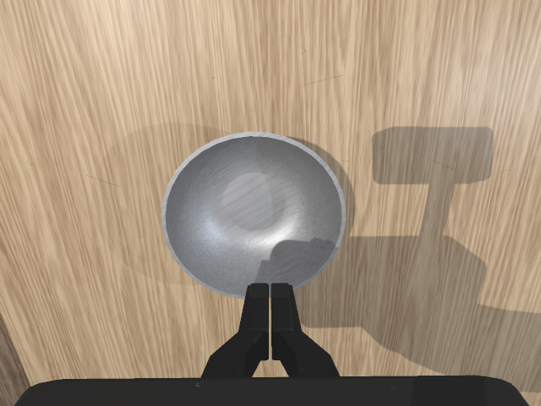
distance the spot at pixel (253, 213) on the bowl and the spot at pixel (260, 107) 86 mm
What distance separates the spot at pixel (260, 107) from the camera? 255 mm
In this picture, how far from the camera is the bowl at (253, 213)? 283 mm
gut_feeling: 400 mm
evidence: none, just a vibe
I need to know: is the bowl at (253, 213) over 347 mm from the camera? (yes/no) No
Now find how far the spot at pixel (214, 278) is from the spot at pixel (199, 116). 127 mm
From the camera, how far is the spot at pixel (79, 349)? 332 mm
